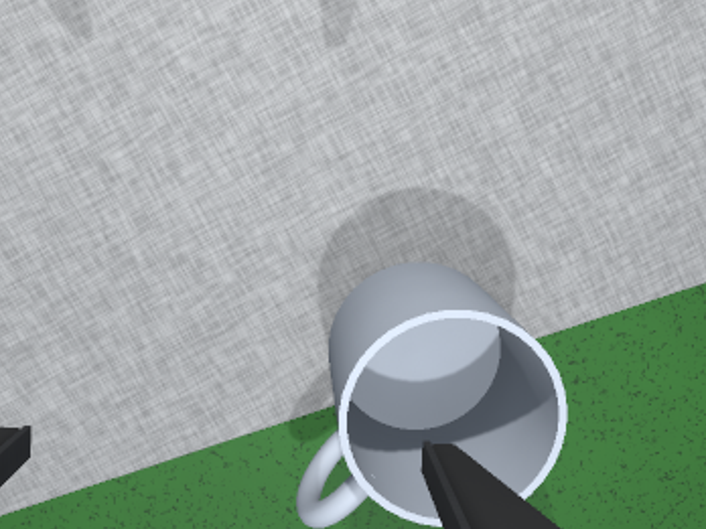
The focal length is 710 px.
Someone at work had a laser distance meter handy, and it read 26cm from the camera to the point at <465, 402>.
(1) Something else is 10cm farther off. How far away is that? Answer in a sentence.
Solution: That comes to 36cm.
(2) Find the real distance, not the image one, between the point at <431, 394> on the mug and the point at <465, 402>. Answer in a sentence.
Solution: The distance from the point at <431, 394> on the mug to the point at <465, 402> is 1.3cm.
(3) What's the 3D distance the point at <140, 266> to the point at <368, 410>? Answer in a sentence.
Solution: The point at <140, 266> and the point at <368, 410> are 9.5cm apart.
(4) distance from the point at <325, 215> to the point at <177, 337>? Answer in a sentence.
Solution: The distance from the point at <325, 215> to the point at <177, 337> is 6.8cm.
